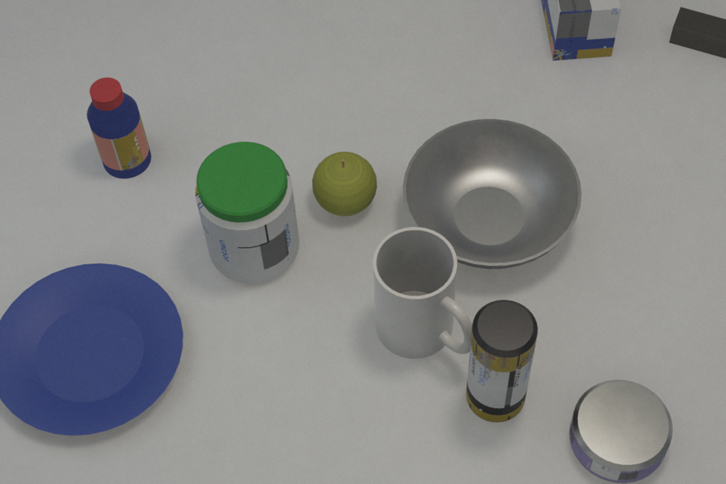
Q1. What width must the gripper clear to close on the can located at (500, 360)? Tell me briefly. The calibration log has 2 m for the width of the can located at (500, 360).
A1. That 2 m doesn't fit this picture. I'd estimate 2 inches.

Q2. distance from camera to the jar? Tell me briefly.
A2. It's about 44 inches away.

